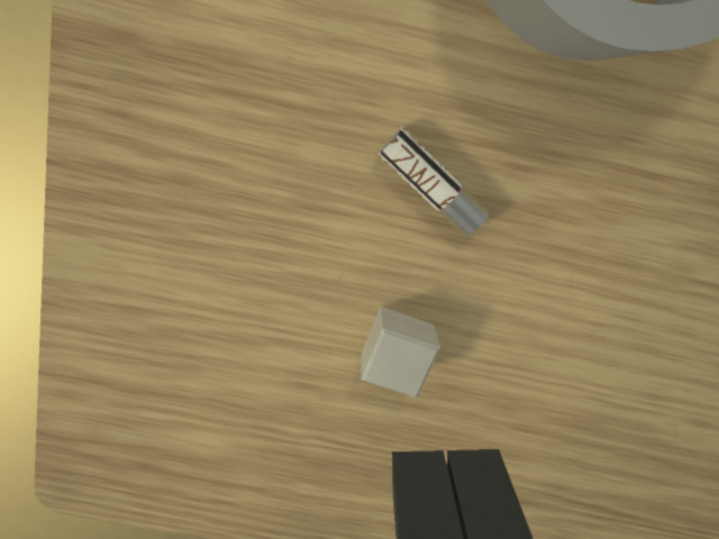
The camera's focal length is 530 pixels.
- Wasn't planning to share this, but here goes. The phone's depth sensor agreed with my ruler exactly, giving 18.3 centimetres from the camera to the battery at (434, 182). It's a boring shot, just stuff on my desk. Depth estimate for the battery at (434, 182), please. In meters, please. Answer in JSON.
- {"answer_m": 0.183}
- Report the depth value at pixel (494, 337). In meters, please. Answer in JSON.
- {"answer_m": 0.216}
